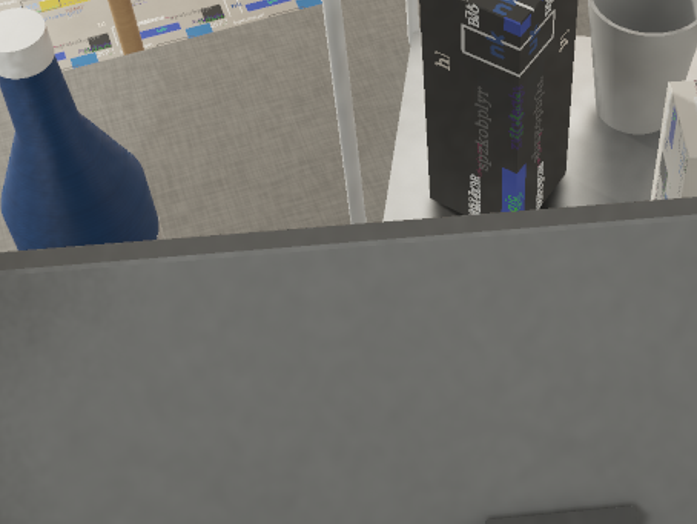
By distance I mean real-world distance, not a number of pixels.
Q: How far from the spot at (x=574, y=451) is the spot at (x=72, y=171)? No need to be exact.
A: 13 inches
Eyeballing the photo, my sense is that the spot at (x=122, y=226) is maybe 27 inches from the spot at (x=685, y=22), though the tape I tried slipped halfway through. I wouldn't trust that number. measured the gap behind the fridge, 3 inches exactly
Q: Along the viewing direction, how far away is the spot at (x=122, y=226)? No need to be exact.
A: 28 inches
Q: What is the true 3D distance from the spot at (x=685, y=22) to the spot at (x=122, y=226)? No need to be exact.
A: 17 inches
